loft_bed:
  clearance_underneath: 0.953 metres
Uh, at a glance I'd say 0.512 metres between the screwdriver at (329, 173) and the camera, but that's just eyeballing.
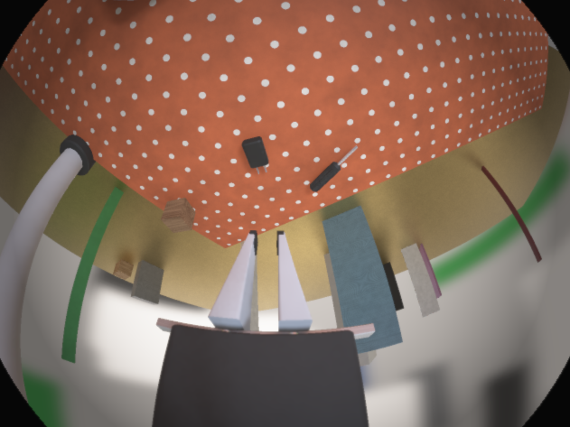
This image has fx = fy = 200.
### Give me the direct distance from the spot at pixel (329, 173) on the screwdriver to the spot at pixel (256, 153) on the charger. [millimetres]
127 mm

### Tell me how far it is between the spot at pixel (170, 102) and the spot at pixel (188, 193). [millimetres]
185 mm

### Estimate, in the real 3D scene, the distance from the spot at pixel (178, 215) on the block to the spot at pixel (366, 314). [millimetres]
1451 mm

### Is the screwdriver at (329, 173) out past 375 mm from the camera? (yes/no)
no

